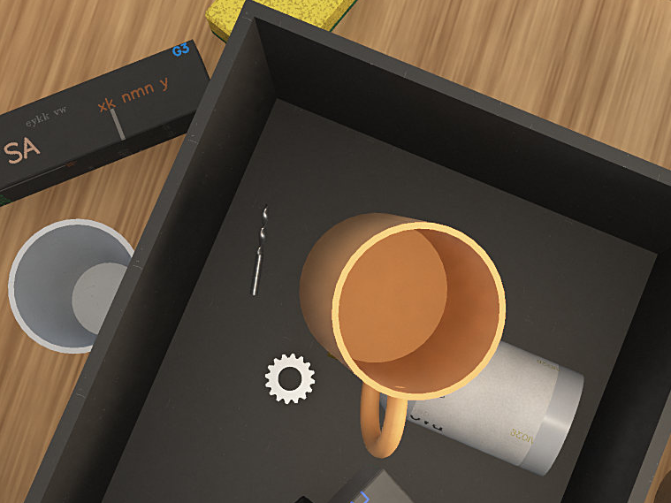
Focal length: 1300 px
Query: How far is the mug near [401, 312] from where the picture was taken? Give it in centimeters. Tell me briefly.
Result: Roughly 69.5 cm.
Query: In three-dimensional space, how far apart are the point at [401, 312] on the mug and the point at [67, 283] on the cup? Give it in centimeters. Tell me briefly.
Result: Approximately 20.2 cm.
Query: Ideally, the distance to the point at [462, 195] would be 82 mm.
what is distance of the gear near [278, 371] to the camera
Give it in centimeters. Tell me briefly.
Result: Roughly 75 cm.
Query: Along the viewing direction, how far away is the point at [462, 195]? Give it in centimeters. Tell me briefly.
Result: Looks like 77.4 cm.
